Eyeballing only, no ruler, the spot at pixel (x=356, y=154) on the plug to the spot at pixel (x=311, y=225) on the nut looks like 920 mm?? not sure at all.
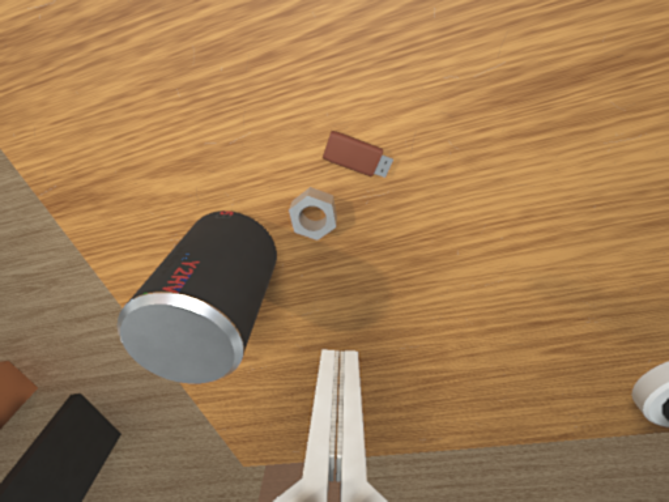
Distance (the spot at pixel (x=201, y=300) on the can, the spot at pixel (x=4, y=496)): 2097 mm
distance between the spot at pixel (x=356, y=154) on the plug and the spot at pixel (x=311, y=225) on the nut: 65 mm
